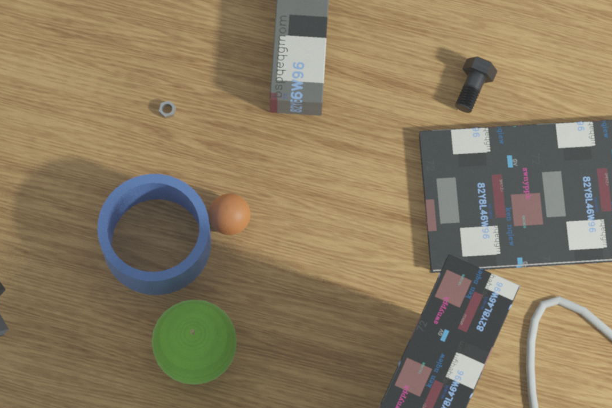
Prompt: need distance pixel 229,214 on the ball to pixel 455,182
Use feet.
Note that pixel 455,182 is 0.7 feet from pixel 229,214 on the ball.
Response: 0.7 feet.

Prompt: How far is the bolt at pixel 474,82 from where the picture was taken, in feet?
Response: 5.9 feet.

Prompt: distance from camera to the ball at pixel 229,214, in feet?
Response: 5.7 feet.

